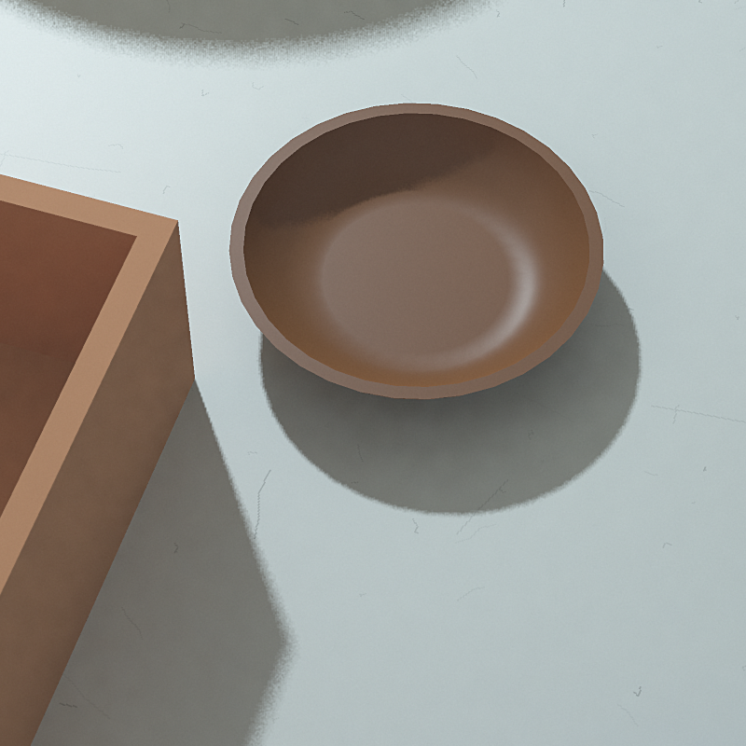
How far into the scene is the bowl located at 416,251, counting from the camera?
50 centimeters.
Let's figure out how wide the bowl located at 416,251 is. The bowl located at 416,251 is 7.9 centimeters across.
7.9 centimeters.
